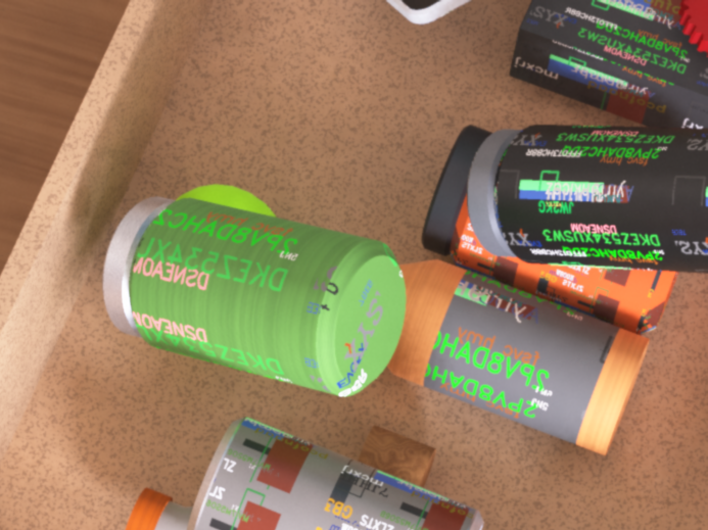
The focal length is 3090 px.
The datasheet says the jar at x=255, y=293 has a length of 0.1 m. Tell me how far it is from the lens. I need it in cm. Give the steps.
Physical size = 10.0 cm, as given
Opposite edges: (106, 260), (401, 327)
Size in pixels = sqrt((401 - 106)^2 + (327 - 260)^2) = 303 px
Distance from the camera = focal length * physical size / size in pixels = 3090 * 10.0 / 303 = 102.0 cm
